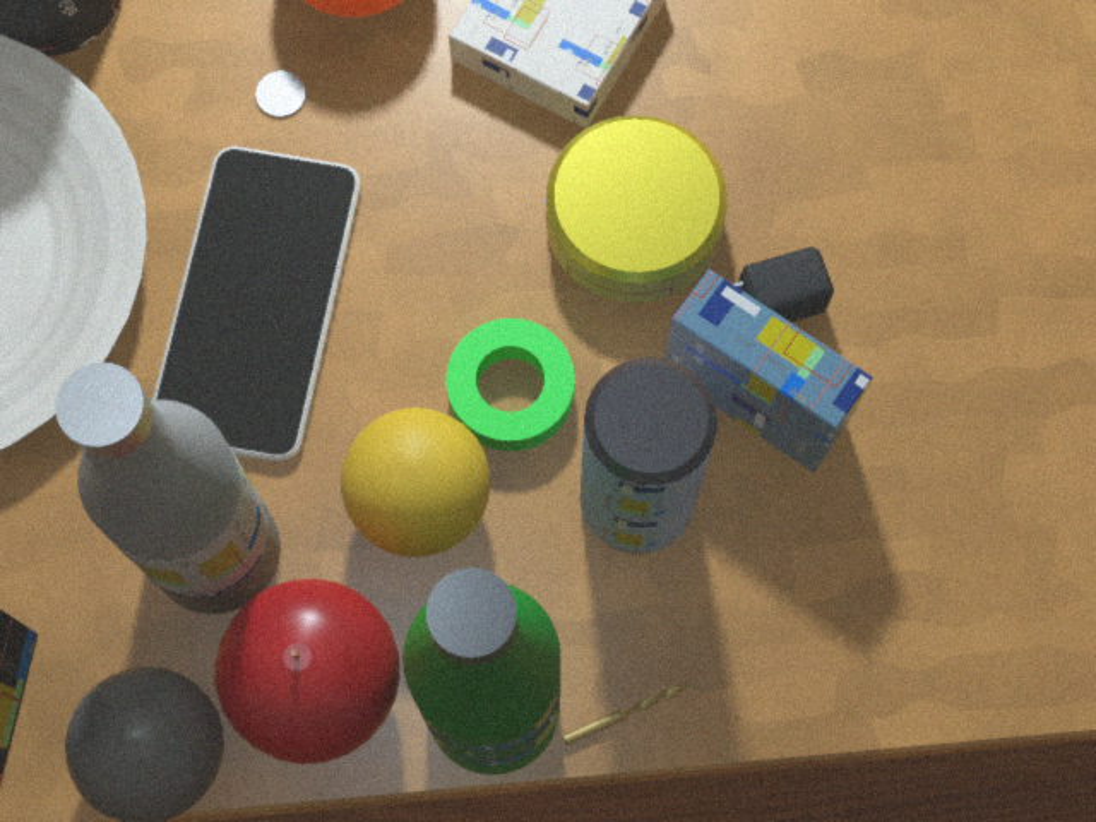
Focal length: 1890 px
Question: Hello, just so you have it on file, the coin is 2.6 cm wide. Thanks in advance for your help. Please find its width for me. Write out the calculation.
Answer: True span = 2.6 cm (as stated)
There's nothing to calculate: the width is 2.6 cm.
